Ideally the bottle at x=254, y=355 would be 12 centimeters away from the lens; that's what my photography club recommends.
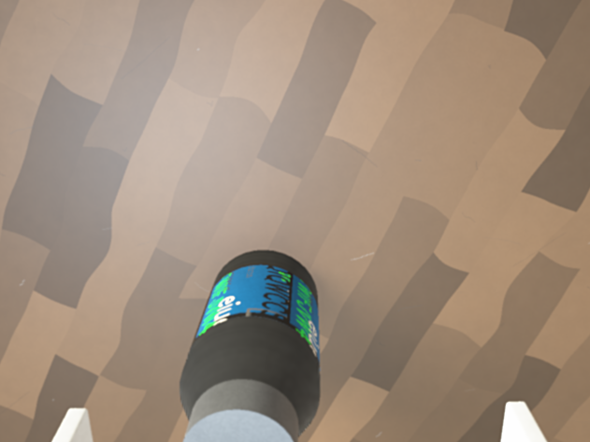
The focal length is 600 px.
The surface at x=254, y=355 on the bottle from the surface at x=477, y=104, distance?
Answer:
11.8 centimeters
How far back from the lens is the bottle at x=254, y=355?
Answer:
16.6 centimeters
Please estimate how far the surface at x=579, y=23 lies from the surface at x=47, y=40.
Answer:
18.2 centimeters
